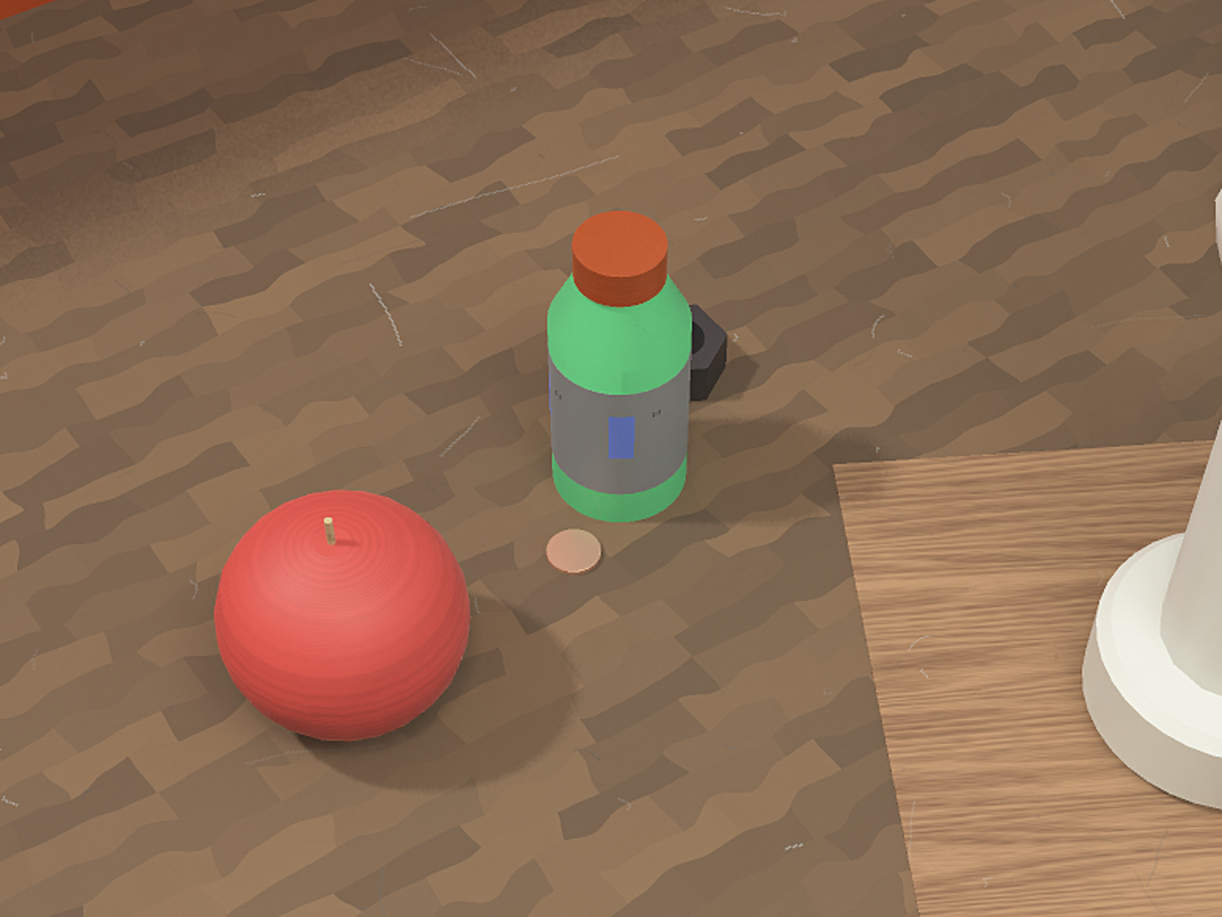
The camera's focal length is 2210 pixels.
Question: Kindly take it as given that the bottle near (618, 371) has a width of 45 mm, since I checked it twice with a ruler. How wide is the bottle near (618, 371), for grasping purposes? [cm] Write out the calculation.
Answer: True size = 4.5 cm (given)
There's nothing to calculate: the width is 4.5 cm.
